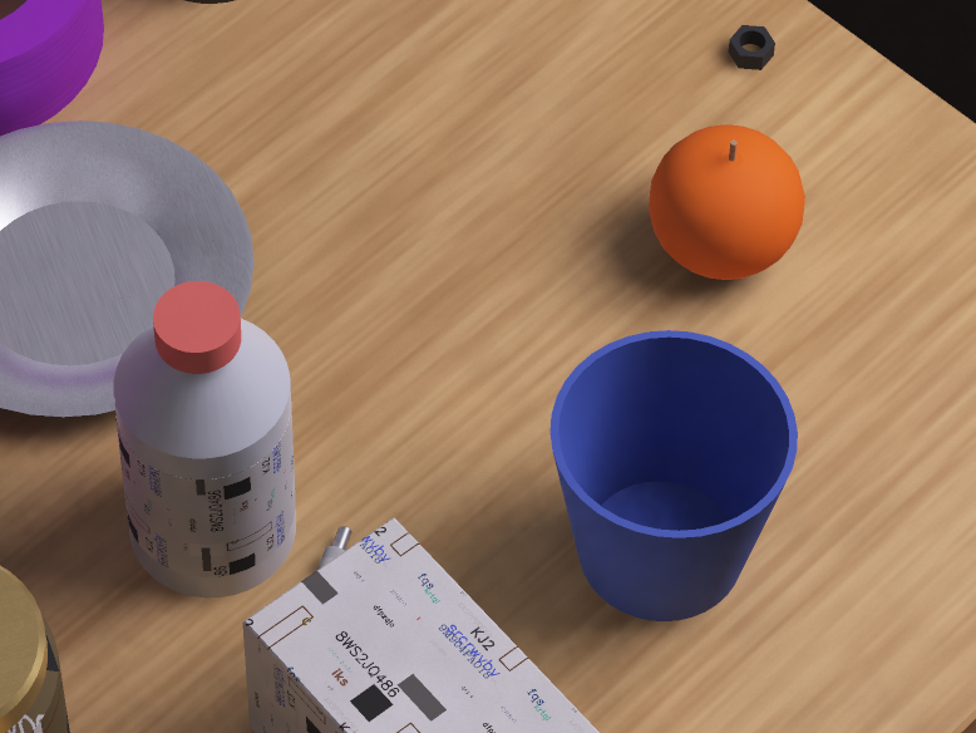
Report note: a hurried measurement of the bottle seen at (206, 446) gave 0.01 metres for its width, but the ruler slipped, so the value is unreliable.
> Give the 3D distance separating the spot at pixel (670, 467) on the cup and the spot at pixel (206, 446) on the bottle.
The spot at pixel (670, 467) on the cup and the spot at pixel (206, 446) on the bottle are 0.19 metres apart.
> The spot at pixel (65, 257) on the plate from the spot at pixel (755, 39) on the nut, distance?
In the real scene, the spot at pixel (65, 257) on the plate and the spot at pixel (755, 39) on the nut are separated by 0.3 metres, point to point.
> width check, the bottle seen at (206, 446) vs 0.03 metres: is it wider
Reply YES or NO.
YES
